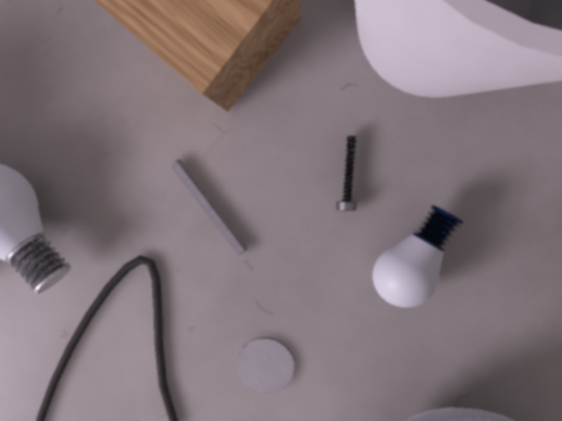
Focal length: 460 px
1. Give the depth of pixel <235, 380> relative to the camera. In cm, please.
~18.4 cm.
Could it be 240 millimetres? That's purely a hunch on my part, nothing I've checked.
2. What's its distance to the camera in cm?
~18.4 cm.
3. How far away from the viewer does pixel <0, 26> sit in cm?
~17.9 cm.
